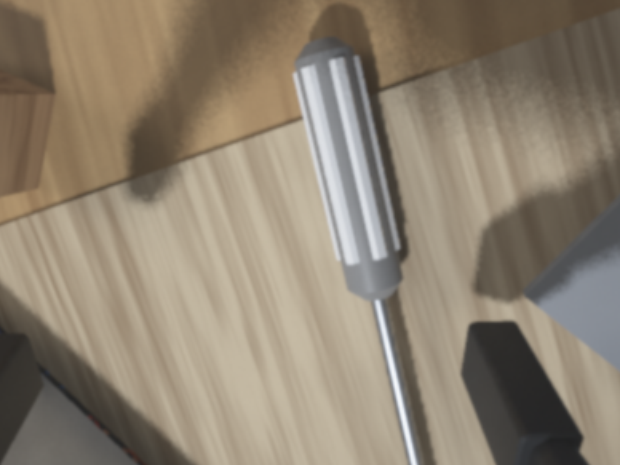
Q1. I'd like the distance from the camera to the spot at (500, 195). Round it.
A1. 12 cm

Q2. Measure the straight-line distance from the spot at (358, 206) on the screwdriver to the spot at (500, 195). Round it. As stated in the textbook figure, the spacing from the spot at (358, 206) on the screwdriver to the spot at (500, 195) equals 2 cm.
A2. 2 cm

